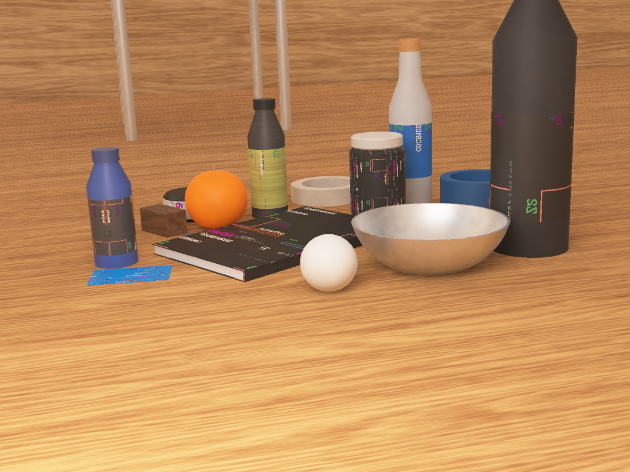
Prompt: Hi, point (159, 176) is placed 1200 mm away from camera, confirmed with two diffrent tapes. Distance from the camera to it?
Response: 1200 mm

